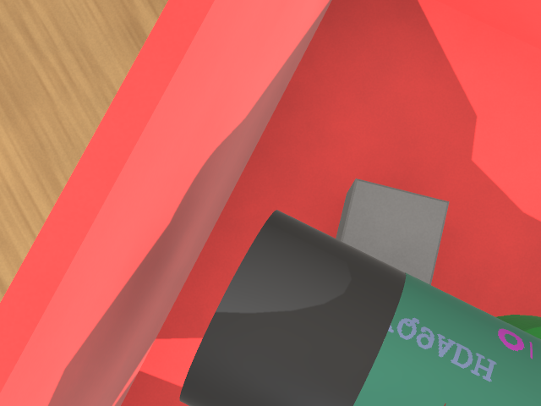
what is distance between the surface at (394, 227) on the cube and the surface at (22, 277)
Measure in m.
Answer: 0.162
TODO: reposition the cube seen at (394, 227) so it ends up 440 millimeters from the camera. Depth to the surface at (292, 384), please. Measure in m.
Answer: 0.186
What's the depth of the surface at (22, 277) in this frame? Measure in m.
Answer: 0.139
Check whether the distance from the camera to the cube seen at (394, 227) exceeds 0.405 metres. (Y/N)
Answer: N.
